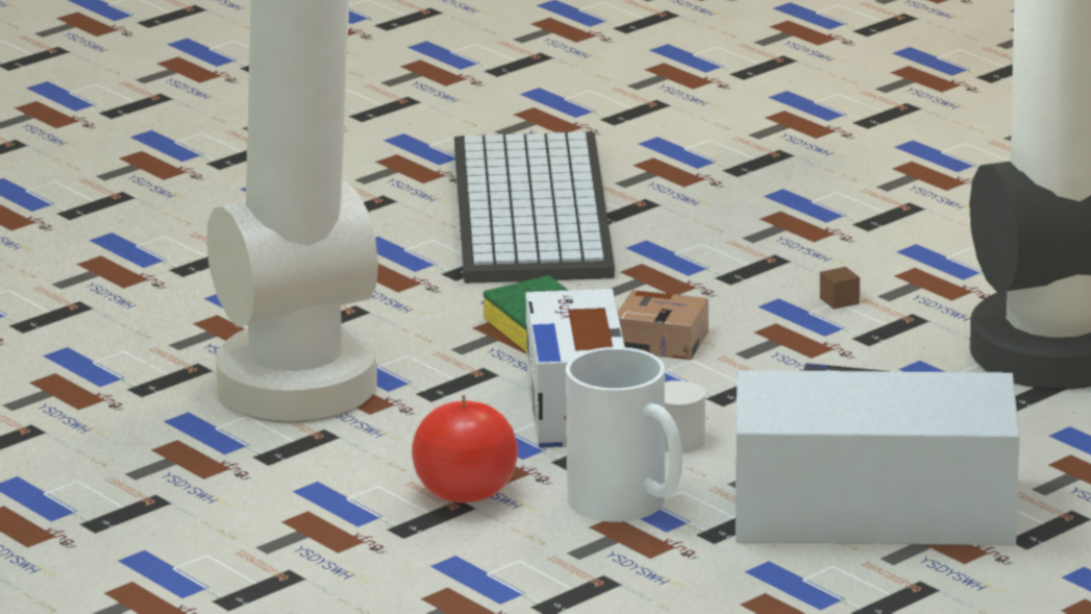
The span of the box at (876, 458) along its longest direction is 0.7 feet.
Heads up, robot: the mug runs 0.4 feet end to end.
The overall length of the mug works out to 0.4 feet.
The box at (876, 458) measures 0.4 feet across.
